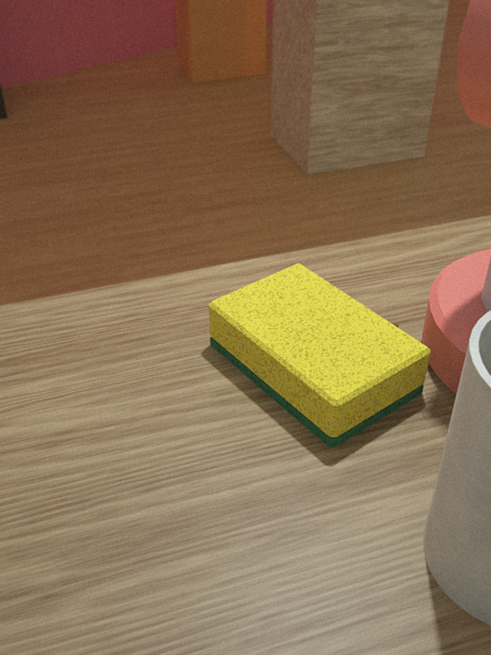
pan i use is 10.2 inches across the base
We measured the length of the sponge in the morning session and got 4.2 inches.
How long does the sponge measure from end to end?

4.2 inches

